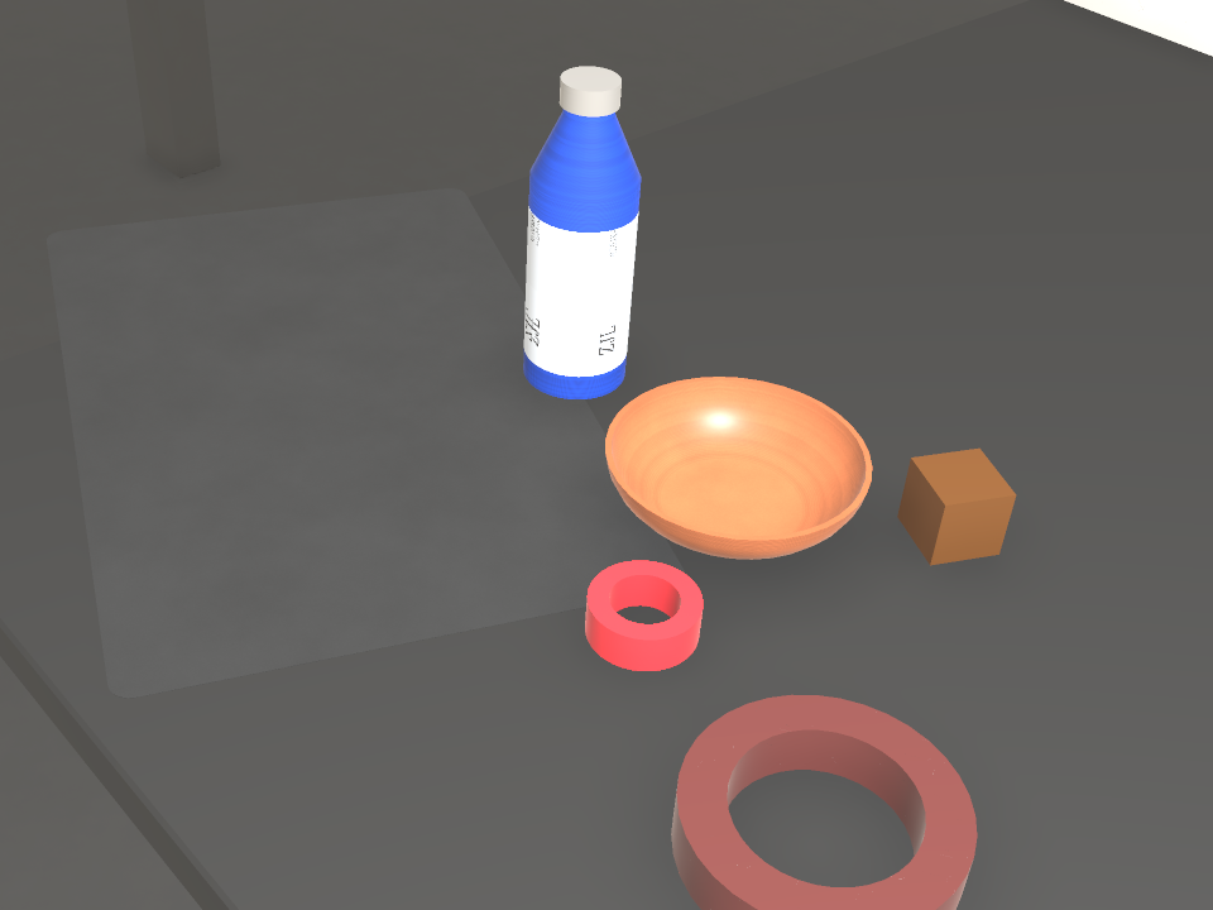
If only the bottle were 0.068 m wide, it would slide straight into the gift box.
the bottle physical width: 0.055 m
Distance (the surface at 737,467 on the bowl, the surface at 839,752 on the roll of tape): 0.2 m
